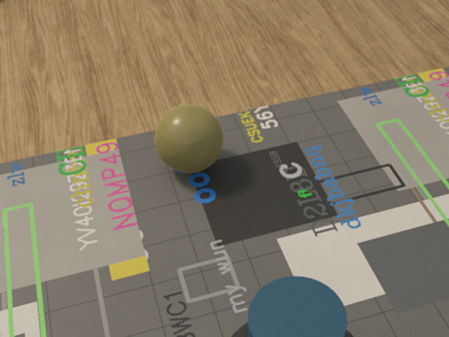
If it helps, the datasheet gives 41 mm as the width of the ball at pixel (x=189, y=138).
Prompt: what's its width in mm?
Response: No need to estimate: it's 41 mm.

